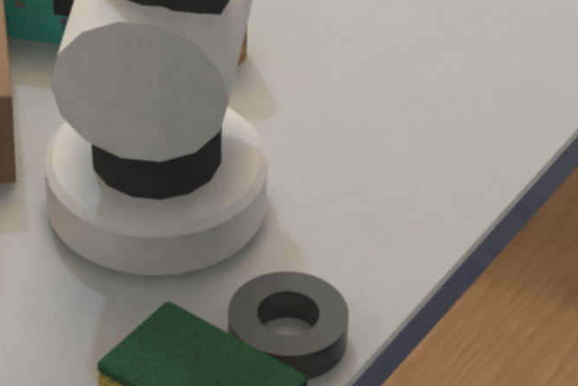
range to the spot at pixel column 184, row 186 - 1.5 meters
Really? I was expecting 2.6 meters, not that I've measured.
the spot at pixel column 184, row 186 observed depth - 1.5 meters
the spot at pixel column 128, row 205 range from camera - 1.5 meters
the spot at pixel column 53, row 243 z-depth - 1.6 meters
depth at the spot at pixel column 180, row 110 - 1.5 meters
